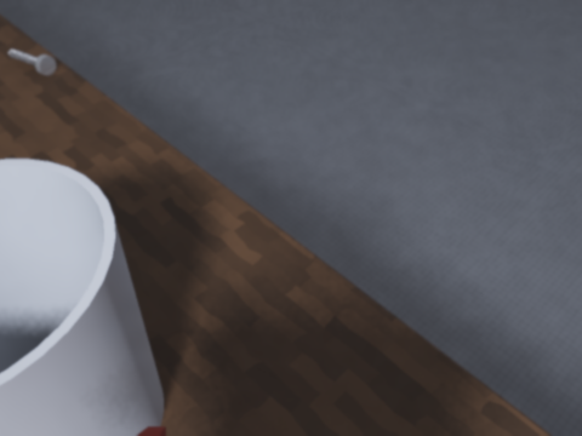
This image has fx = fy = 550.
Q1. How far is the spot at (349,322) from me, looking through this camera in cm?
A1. 25.6 cm

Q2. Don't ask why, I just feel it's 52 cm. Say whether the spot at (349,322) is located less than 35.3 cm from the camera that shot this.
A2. yes

